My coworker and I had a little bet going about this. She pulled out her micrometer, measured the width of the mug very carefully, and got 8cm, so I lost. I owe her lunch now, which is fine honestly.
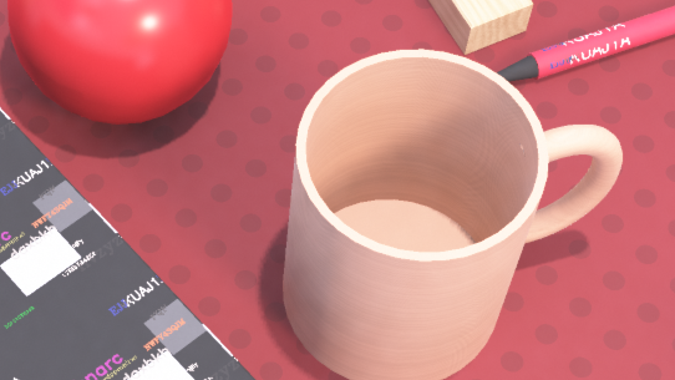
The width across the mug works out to 8cm.
